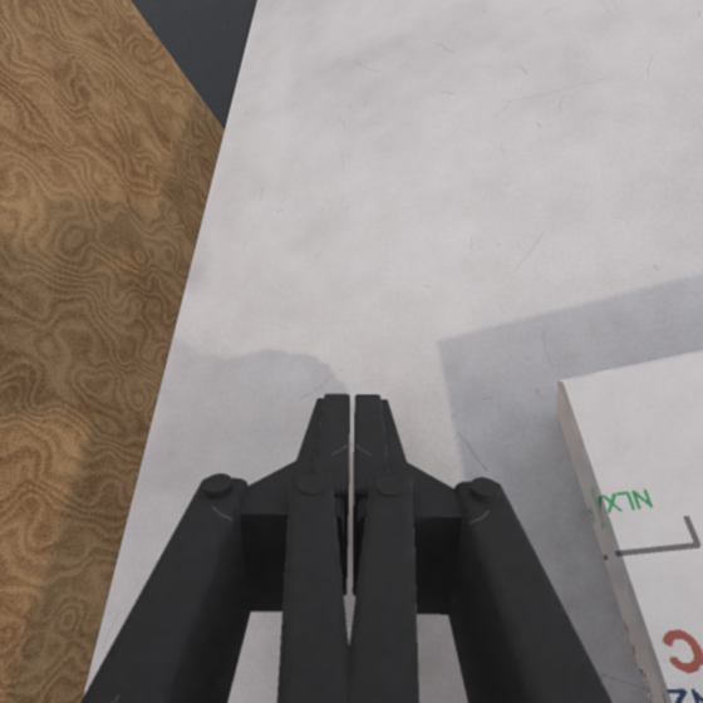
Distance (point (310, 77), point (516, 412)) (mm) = 181
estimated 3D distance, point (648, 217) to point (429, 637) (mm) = 116
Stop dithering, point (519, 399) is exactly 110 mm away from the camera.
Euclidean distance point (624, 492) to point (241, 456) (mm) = 97
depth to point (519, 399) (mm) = 110
